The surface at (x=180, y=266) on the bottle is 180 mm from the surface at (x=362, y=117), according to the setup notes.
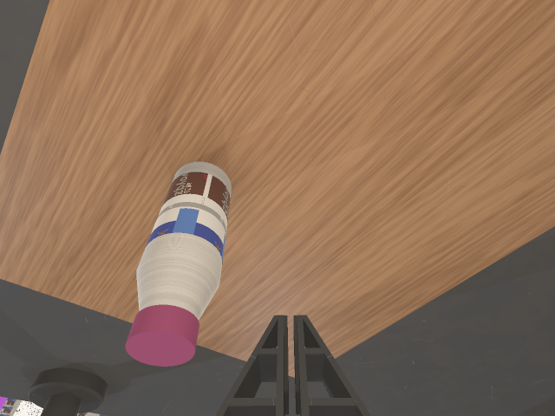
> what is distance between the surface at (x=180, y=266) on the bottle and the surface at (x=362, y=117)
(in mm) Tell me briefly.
180 mm
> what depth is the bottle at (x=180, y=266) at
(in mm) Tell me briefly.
183 mm from the camera.
